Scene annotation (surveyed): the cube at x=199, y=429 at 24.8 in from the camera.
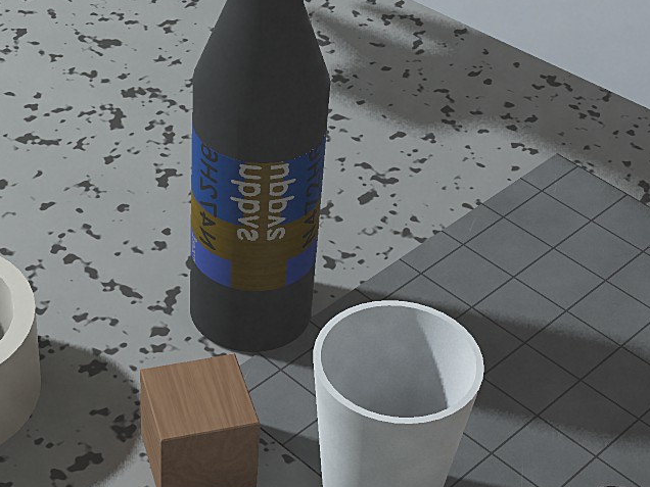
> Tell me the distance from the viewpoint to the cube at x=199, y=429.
24.8 in
